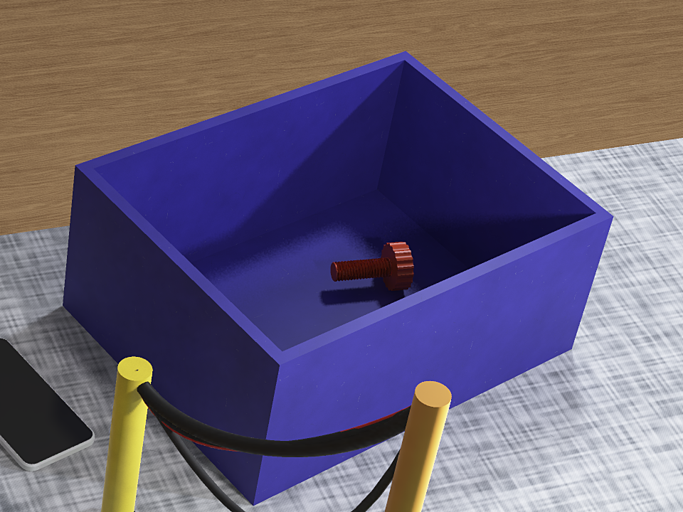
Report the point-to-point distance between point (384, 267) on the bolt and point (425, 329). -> 0.22 m.
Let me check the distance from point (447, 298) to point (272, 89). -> 1.71 m.
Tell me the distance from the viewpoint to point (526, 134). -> 3.4 m.
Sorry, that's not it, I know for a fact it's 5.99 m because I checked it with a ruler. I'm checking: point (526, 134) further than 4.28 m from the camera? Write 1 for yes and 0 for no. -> 1
